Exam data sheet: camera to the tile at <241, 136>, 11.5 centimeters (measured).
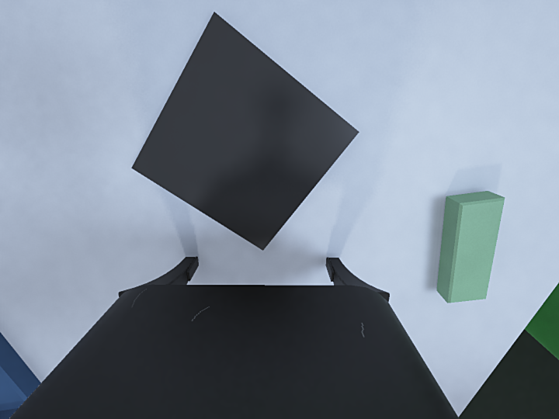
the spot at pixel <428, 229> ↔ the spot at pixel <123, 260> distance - 16.3 centimeters
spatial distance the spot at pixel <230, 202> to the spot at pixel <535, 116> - 14.2 centimeters
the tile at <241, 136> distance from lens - 11.5 centimeters
